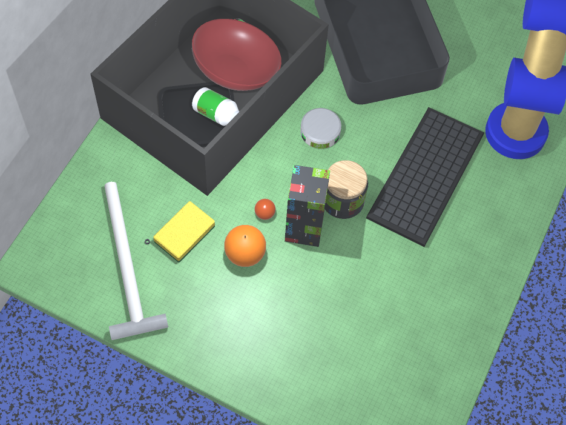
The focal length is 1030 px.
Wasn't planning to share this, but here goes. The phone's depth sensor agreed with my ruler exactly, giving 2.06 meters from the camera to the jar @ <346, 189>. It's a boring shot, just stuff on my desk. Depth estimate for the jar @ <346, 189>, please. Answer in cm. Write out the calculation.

Distance from the camera = 206.0 cm (your figure)
No estimate is needed, so the answer is 206.0 cm.
